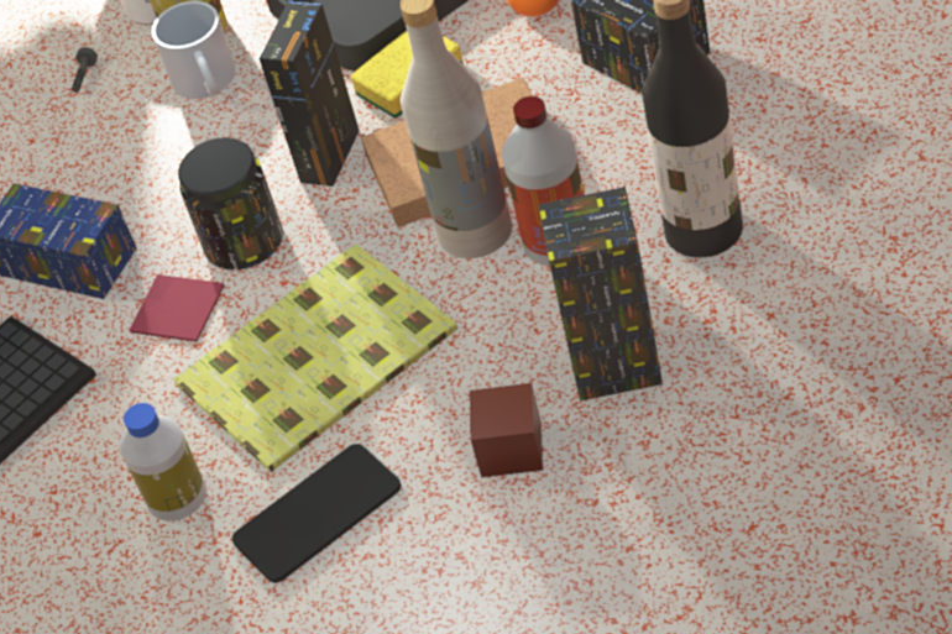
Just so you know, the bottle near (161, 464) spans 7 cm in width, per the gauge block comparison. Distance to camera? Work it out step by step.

Real size = 7.0 cm, as given
Edges: (131, 475), (188, 447)
Size in pixels = √((188 - 131)² + (475 - 447)²) = 64 px
Focal length ≈ 2250 px
Depth = focal length × real size / size in pixels = 2250 × 7.0 / 64 = 246.1 cm
